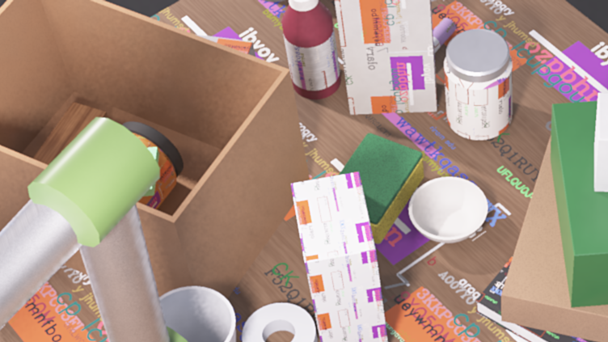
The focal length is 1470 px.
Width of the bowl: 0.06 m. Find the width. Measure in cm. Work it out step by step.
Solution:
Physical span ≈ 6.0 cm (as stated)
There's nothing to calculate: the width is 6.0 cm.
